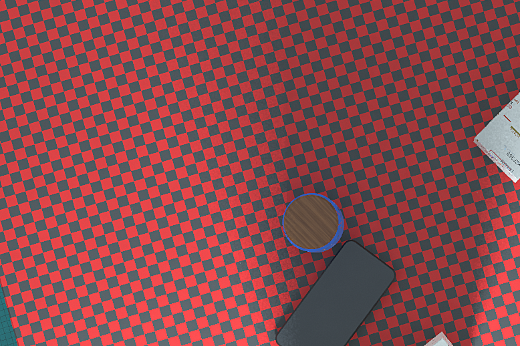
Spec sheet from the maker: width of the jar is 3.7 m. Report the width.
Roughly 0.07 m. The 3.7 m figure must have the wrong number or unit.

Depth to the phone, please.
2.49 m

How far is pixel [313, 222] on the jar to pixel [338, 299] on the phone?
0.13 m

